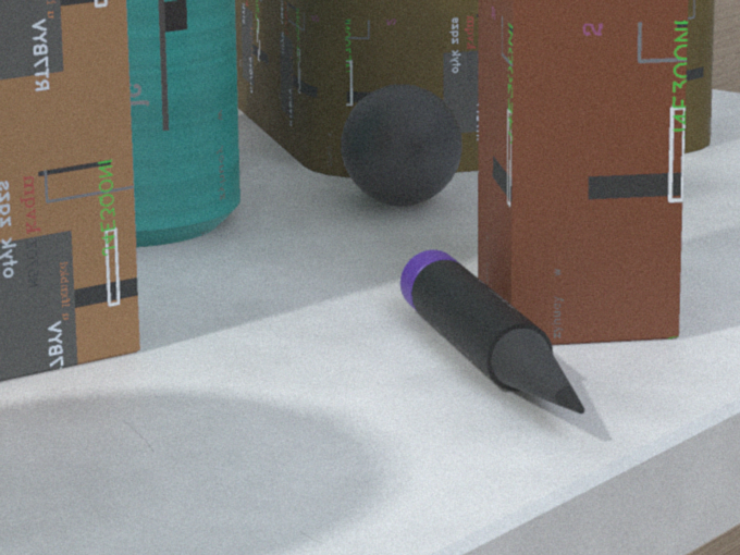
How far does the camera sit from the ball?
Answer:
About 681 mm from the camera.
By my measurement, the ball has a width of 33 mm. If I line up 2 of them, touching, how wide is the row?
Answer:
That would be 66 mm.
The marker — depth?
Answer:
That's 555 mm.
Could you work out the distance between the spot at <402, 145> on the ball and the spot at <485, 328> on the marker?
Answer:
144 mm
